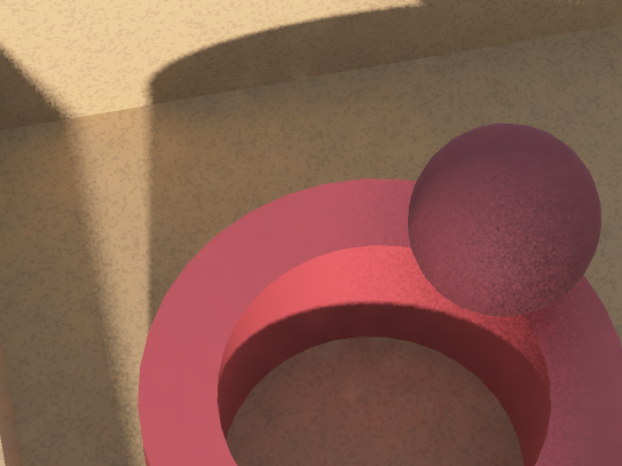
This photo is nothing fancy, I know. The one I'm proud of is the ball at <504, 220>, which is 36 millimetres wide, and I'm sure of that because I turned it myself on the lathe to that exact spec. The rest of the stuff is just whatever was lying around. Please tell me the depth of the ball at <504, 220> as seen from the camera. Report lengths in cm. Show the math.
True size ≈ 3.6 cm, as given
Edge pixels: (436, 288), (573, 151)
Size in pixels = sqrt((573 - 436)^2 + (288 - 151)^2) = 194 px
Focal length ≈ 1950 px
Distance from the camera = focal length * true size / size in pixels = 1950 * 3.6 / 194 = 36.2 cm
